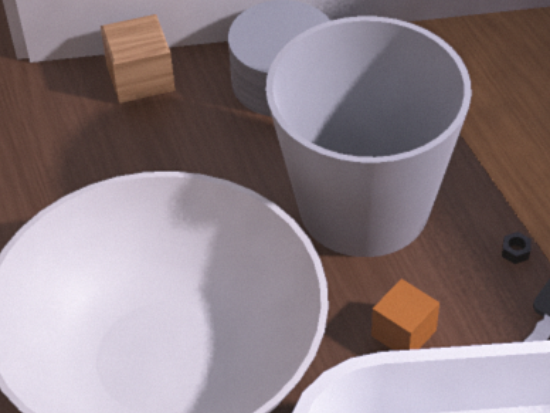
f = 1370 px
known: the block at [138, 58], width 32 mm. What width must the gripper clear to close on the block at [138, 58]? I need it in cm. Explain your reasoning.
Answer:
True size = 3.2 cm (given)
Answer: 3.2 cm
